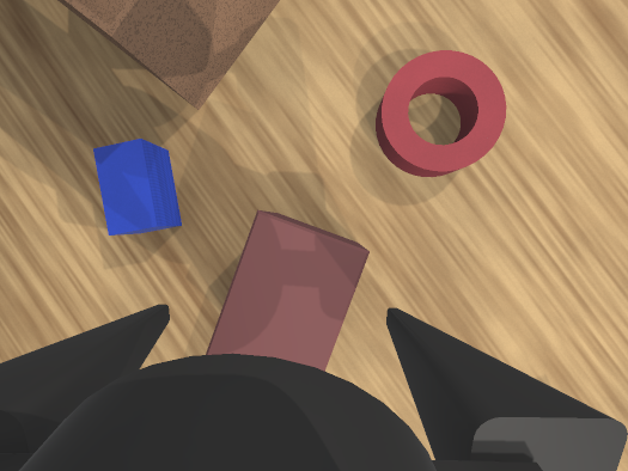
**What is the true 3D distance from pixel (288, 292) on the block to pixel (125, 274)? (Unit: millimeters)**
~114 mm

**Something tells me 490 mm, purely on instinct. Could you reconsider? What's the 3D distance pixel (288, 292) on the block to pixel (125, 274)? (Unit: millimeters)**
~114 mm

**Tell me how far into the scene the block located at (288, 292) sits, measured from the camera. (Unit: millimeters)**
~118 mm

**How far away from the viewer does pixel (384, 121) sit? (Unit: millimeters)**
~144 mm

